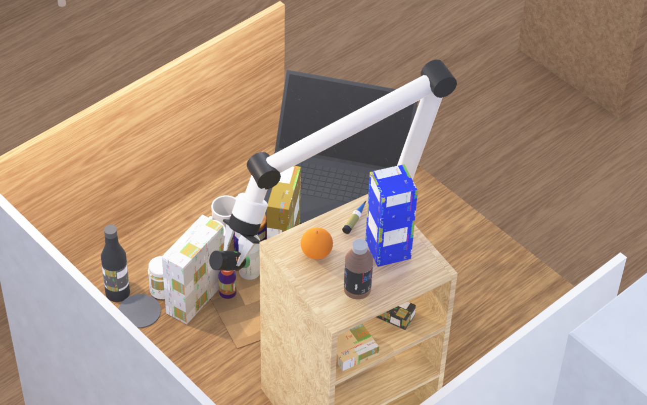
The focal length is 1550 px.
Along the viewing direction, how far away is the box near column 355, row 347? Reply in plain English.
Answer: It's roughly 3.21m from the lens.
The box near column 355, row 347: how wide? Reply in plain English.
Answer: roughly 0.08m
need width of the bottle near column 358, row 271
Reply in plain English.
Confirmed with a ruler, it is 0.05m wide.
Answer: 0.05m wide.
